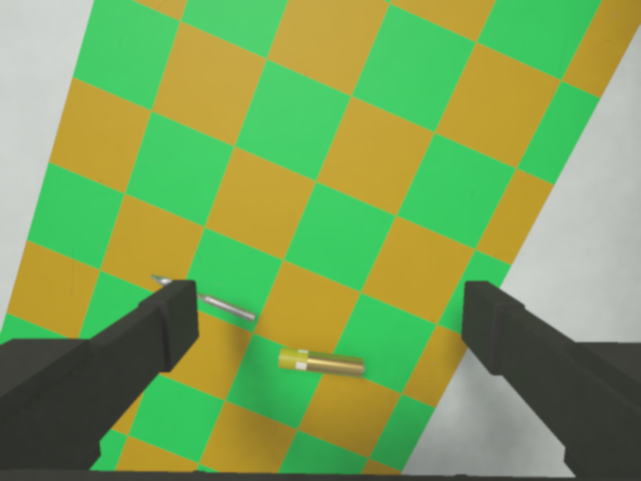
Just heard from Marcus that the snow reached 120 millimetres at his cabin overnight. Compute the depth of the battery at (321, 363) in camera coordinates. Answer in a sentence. The depth is 197 millimetres.
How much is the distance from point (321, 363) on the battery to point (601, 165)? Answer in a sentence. The distance is about 170 millimetres.
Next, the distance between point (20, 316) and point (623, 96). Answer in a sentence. It comes to 328 millimetres.
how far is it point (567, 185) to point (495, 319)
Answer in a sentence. I get 106 millimetres.
